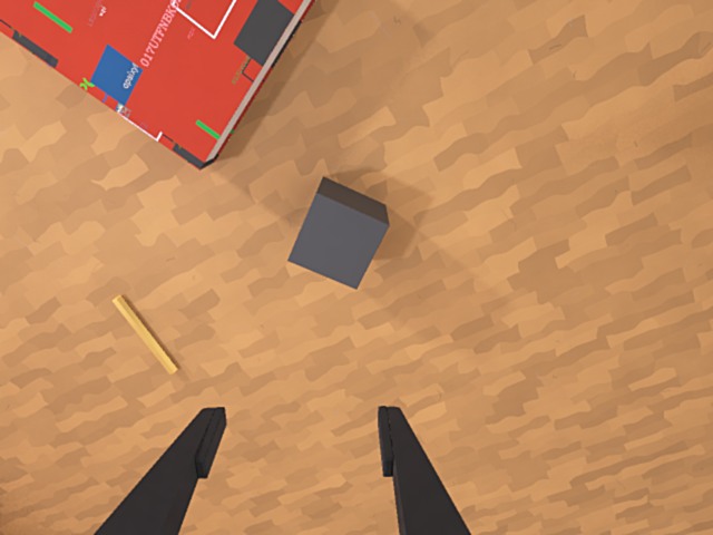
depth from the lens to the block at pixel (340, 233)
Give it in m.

0.269 m

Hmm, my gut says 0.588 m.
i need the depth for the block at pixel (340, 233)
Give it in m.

0.269 m

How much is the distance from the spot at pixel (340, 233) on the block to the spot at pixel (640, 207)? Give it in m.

0.221 m

